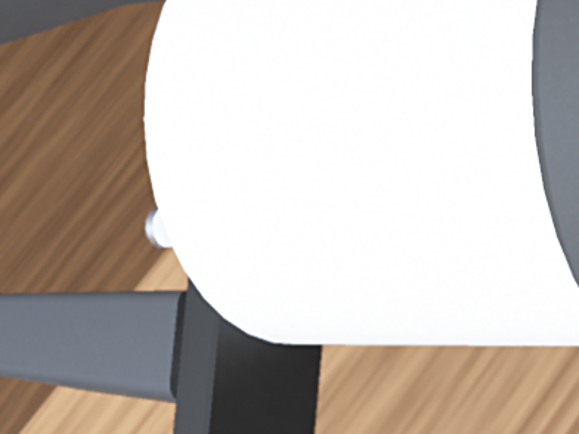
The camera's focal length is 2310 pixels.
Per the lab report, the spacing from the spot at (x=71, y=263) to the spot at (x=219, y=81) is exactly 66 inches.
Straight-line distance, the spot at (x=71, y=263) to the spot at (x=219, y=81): 66 inches.
